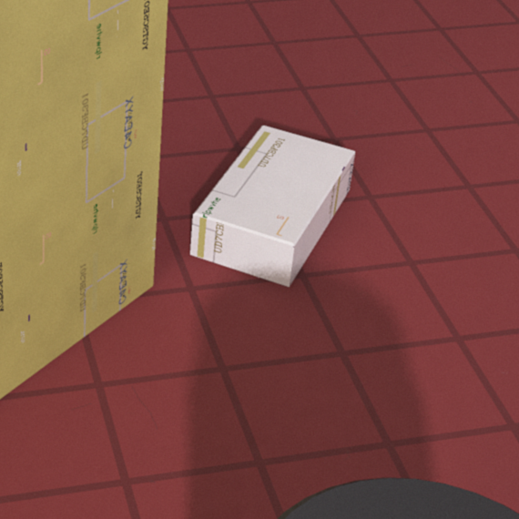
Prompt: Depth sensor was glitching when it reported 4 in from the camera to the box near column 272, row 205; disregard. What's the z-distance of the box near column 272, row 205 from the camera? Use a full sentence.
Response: Relative to the camera, the box near column 272, row 205 sits at a depth of 21 in.

